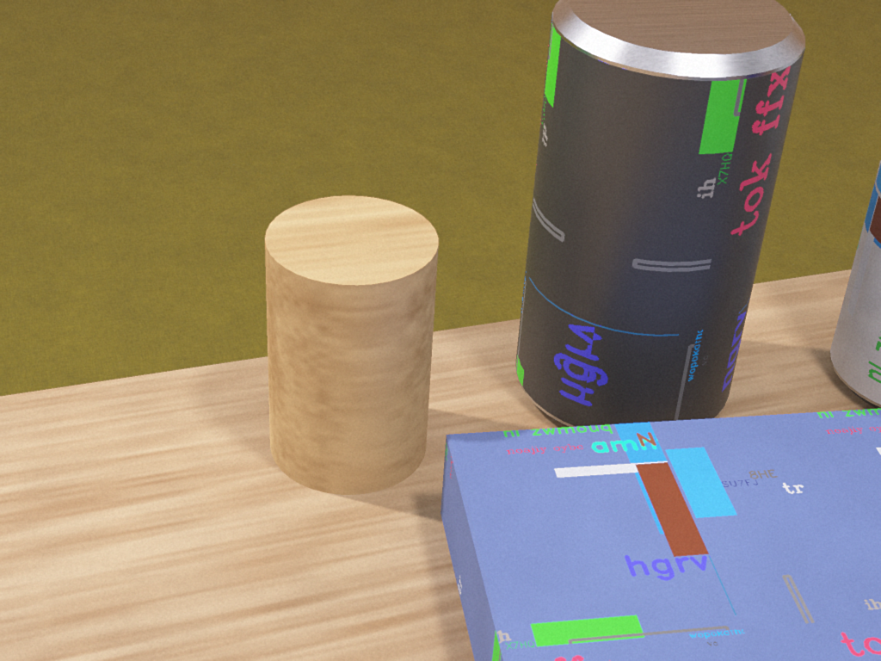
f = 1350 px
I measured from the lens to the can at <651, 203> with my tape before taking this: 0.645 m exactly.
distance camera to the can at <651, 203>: 0.645 m.
